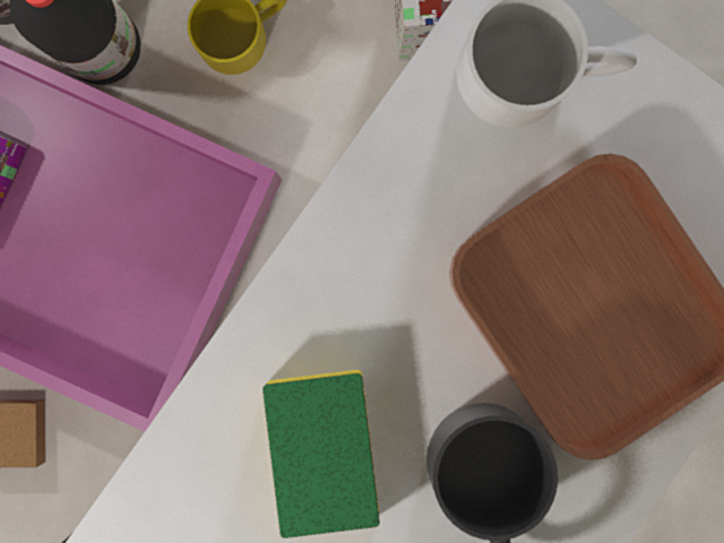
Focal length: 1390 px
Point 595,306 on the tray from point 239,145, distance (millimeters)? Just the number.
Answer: 716
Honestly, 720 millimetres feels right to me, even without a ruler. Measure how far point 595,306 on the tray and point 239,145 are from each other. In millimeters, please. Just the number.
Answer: 716
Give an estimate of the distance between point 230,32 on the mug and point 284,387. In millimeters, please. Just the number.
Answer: 753
